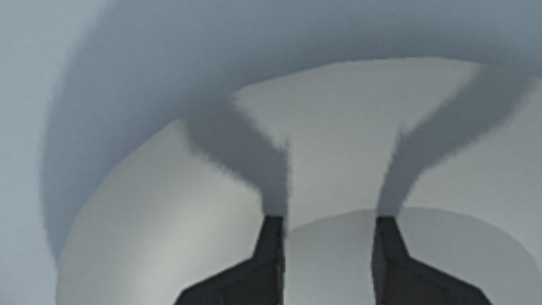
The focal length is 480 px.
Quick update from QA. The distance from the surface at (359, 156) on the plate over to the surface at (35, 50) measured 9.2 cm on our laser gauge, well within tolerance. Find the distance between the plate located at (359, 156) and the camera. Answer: Depth: 11.8 cm.
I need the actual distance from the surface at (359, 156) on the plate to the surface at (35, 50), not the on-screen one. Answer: I get 9.2 cm.
